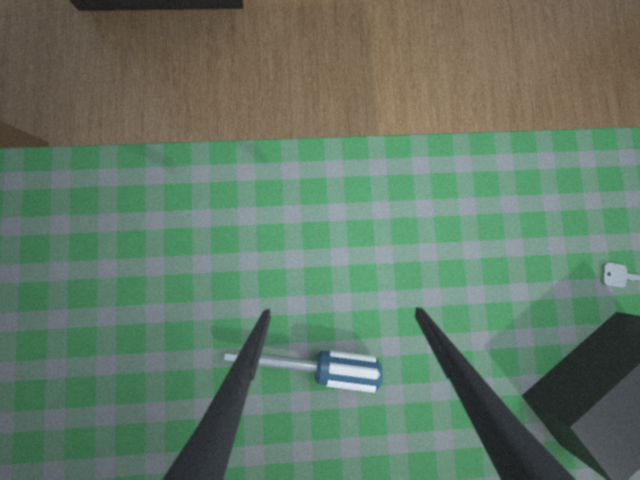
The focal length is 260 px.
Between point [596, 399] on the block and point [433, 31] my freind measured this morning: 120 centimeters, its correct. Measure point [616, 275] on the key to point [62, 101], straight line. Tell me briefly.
Straight line: 143.5 centimeters.
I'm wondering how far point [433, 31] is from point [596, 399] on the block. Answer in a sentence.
I get 120 centimeters.
